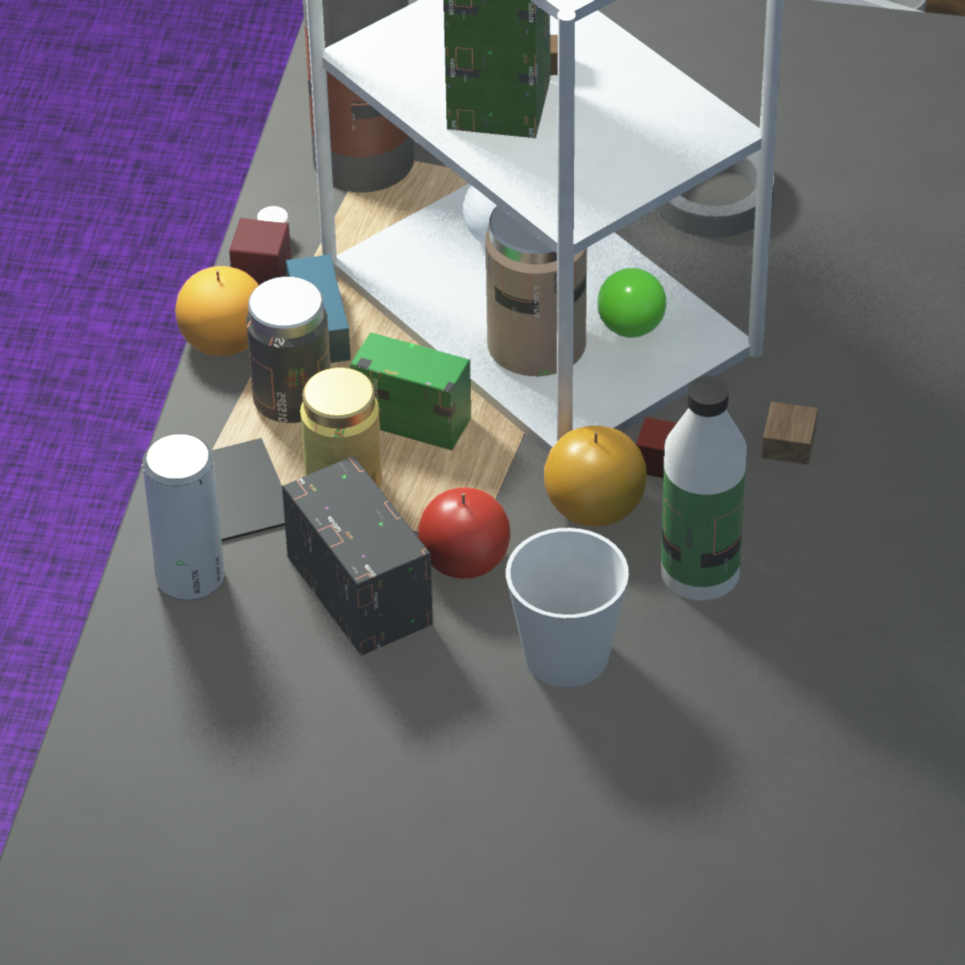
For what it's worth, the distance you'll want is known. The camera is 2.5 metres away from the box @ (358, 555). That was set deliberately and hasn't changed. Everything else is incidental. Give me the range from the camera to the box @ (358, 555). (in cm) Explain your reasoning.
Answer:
Distance from the camera = 250.0 cm (as stated)
So the depth is 250.0 cm.
